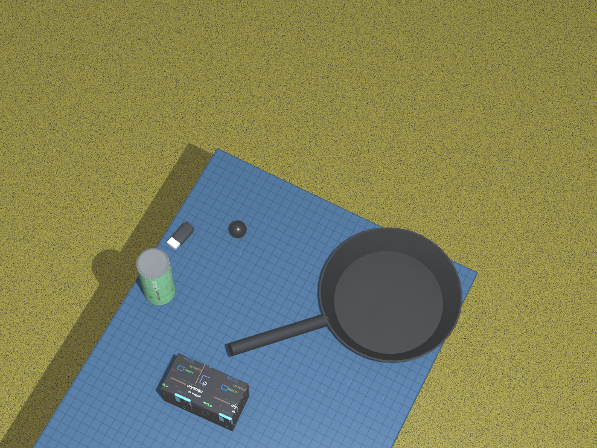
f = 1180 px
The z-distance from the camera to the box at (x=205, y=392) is 1.9 meters.
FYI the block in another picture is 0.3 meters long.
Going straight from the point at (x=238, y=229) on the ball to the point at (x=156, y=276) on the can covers 0.2 meters.
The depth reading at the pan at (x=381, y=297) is 2 meters.
